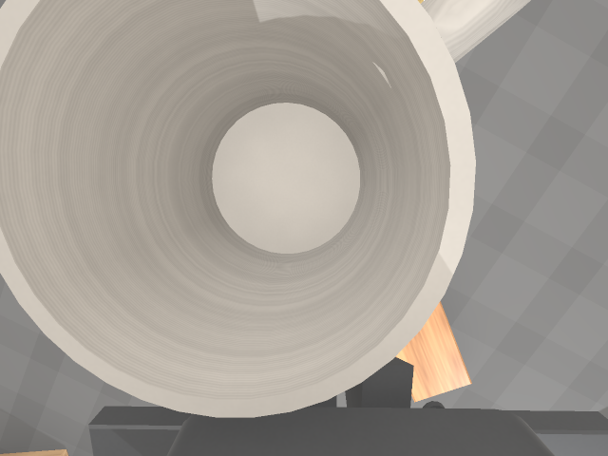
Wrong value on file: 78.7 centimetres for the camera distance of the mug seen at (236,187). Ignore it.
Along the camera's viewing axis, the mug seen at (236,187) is 11.8 centimetres out.
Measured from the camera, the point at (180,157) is 8.9 centimetres away.
